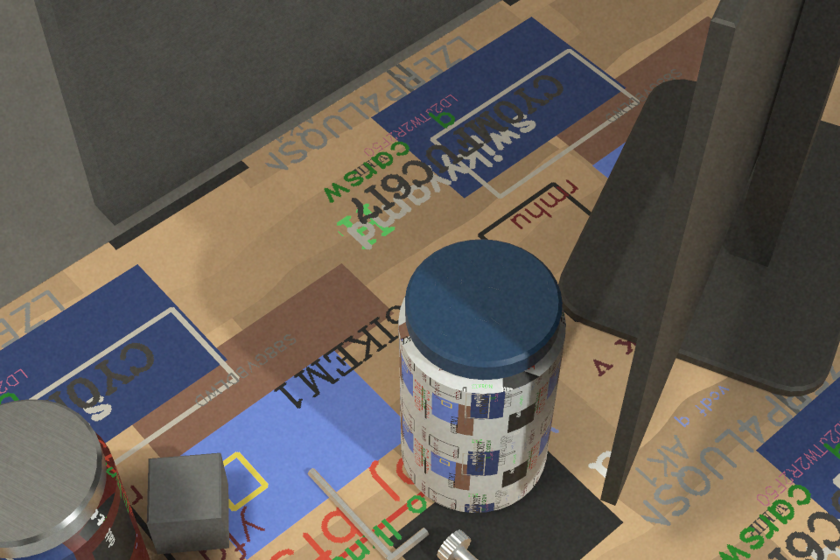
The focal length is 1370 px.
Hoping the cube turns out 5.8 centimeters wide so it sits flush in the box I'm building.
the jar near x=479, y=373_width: 7.9 centimeters
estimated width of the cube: 4.2 centimeters
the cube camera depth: 72.2 centimeters
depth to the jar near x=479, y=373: 64.7 centimeters
